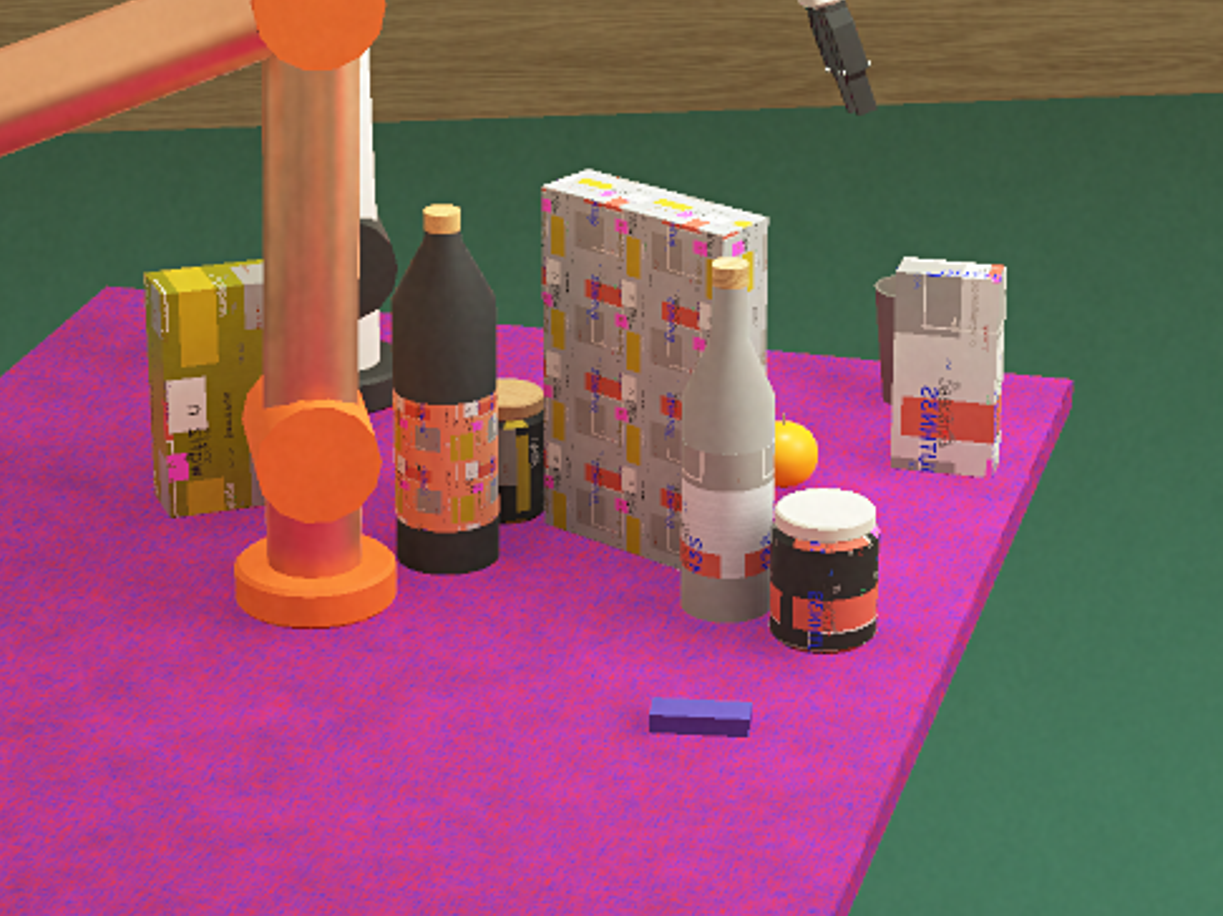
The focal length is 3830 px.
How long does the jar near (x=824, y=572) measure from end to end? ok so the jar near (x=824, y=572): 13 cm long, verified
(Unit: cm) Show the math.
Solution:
True size ~ 13.0 cm (your figure)
There's nothing to calculate: the length is 13.0 cm.
